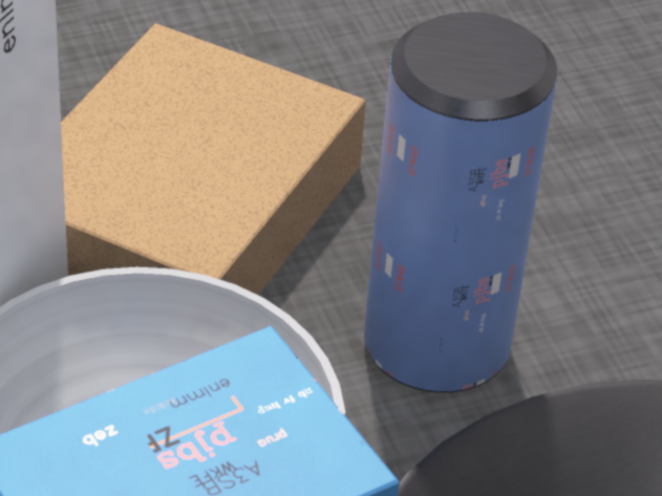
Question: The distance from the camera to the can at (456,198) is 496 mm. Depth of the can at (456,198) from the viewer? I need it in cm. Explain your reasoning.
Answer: Distance from the camera = 49.6 cm (from the question)
No estimate is needed, so the answer is 49.6 cm.
